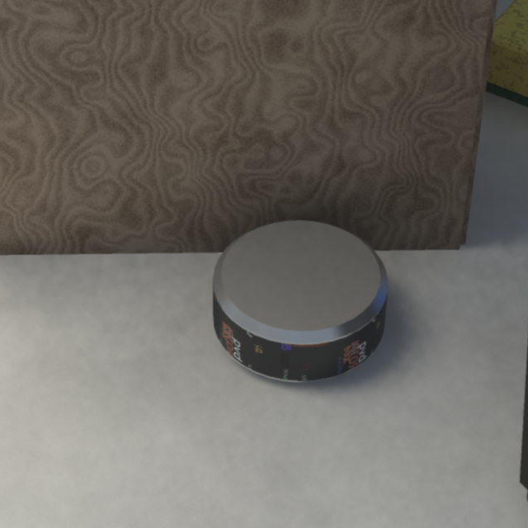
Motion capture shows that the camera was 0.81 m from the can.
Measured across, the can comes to 0.083 m.
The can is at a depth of 0.81 m.
